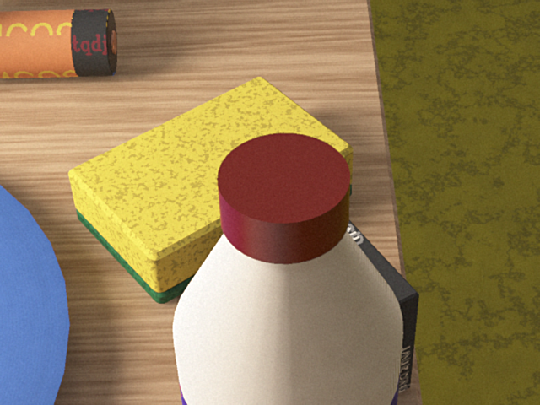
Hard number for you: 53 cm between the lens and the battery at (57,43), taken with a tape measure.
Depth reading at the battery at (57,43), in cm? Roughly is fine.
That's given as 53 cm.
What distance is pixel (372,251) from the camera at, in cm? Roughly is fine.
The camera is 39 cm from pixel (372,251).
